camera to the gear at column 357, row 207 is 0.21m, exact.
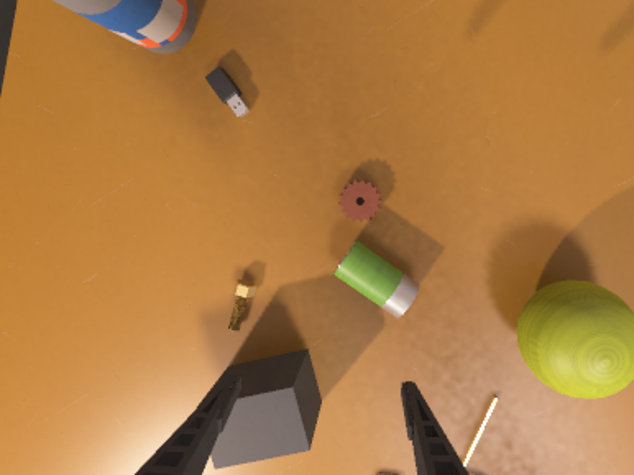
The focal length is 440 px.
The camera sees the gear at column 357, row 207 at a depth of 0.21m.
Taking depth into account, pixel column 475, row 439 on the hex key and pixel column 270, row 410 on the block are 0.11m apart.
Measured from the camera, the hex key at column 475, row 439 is 0.23m away.
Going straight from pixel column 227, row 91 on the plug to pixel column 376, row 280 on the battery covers 0.12m.
